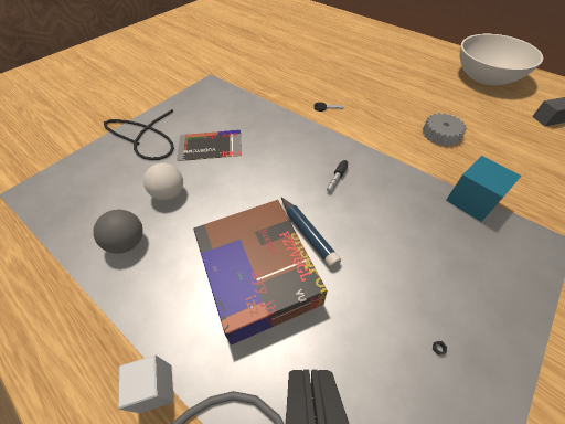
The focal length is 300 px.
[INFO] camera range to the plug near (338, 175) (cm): 36.7
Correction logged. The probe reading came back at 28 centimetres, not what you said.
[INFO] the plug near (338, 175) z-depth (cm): 28
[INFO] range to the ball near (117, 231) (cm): 21.8
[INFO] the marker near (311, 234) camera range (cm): 23.7
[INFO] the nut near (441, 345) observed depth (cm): 19.4
